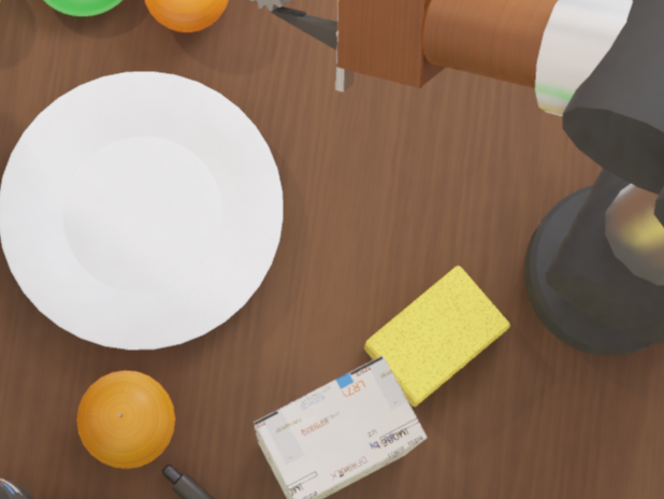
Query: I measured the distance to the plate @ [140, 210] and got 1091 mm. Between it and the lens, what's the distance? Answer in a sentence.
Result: In camera coordinates, the plate @ [140, 210] has a depth of 1091 mm.
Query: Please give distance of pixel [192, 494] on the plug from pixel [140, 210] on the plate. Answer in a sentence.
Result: Between pixel [192, 494] on the plug and pixel [140, 210] on the plate, the distance is 214 mm.
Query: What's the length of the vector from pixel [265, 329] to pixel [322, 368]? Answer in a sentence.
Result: The distance from pixel [265, 329] to pixel [322, 368] is 51 mm.
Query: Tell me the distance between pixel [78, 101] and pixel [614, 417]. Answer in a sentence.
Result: Pixel [78, 101] and pixel [614, 417] are 457 mm apart.
